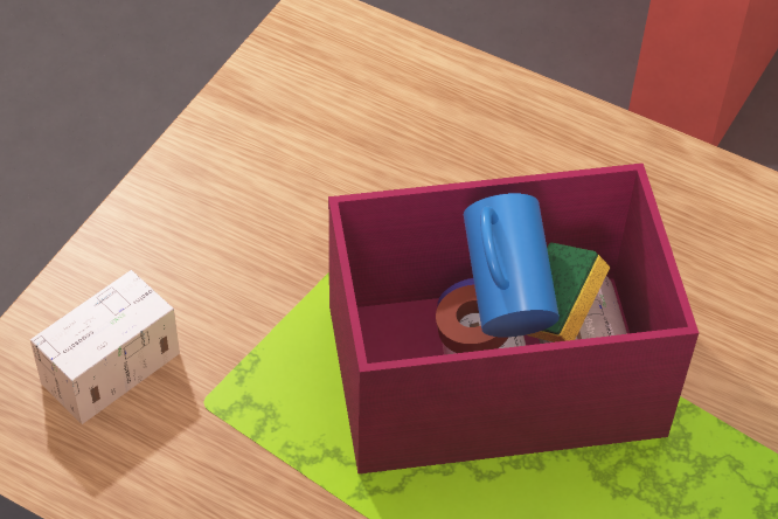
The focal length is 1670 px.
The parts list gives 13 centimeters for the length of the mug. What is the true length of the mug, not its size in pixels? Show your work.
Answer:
Physical size ≈ 13.0 cm (from the question)
So the length is 13.0 cm.
